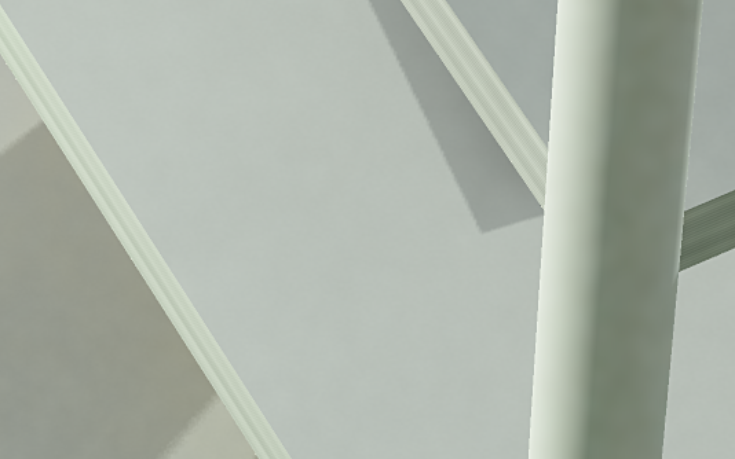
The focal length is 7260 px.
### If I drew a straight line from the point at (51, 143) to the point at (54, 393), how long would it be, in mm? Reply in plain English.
From the point at (51, 143) to the point at (54, 393) it is 51 millimetres.

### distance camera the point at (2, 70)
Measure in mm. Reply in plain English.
Along the camera's viewing axis, the point at (2, 70) is 1211 millimetres out.

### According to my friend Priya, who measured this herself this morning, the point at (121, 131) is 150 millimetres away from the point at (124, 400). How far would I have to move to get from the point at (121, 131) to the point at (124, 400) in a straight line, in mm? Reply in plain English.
Measured in 3D, the distance from the point at (121, 131) to the point at (124, 400) is 150 millimetres.

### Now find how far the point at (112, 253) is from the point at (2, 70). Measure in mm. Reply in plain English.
The 3D distance between the point at (2, 70) and the point at (112, 253) comes to 42 millimetres.

